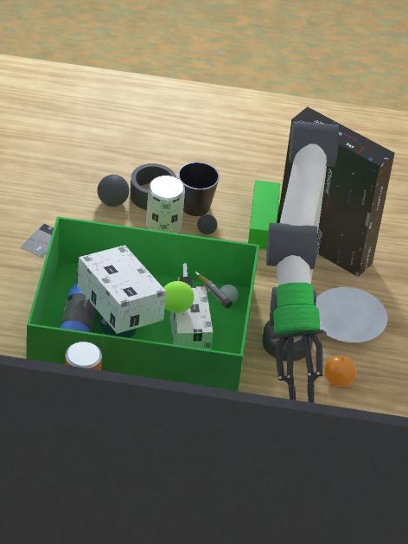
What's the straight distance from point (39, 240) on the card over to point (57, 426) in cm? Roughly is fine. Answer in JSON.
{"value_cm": 72}
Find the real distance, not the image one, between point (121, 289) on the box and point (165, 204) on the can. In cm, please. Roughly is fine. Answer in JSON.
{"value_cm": 33}
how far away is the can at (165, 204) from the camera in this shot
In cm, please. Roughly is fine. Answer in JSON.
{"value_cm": 342}
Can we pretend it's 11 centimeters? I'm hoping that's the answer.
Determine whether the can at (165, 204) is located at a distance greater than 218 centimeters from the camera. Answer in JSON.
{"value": true}
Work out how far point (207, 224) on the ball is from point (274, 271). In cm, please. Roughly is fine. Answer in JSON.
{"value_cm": 17}
